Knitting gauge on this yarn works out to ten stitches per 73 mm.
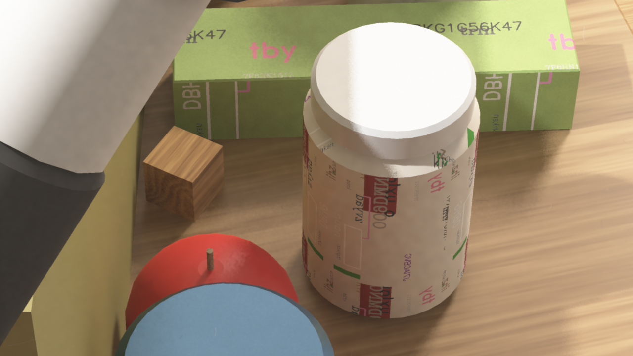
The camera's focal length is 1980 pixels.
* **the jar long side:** 121 mm
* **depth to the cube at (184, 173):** 827 mm
